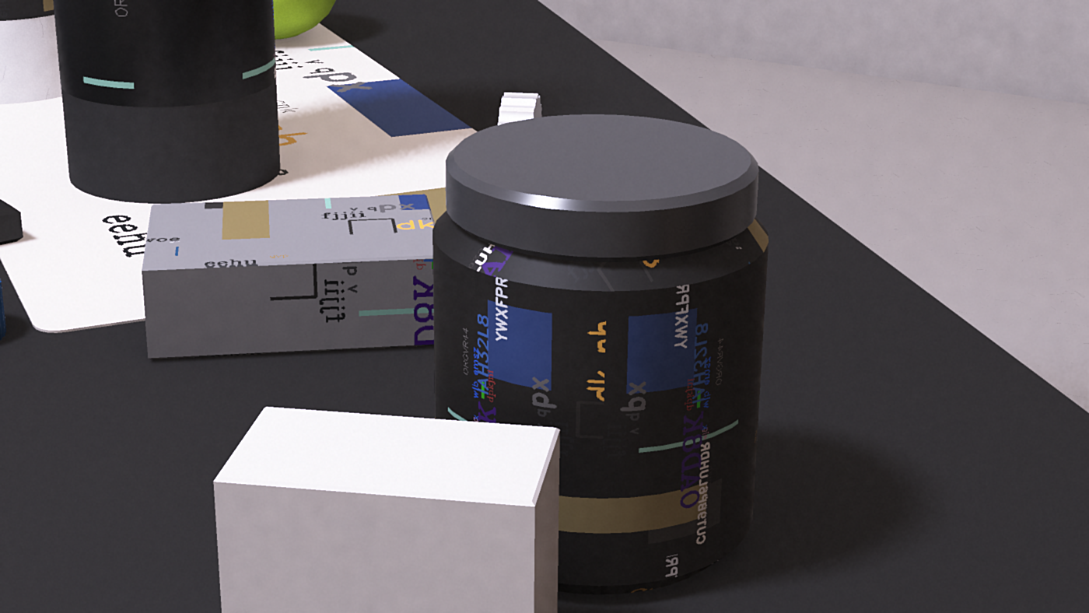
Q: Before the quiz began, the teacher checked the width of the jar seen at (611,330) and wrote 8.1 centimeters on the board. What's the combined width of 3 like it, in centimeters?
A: Going by the figure you gave, it's 24.3 centimeters.
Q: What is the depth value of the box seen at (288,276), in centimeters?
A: The camera is 58.4 centimeters from the box seen at (288,276).
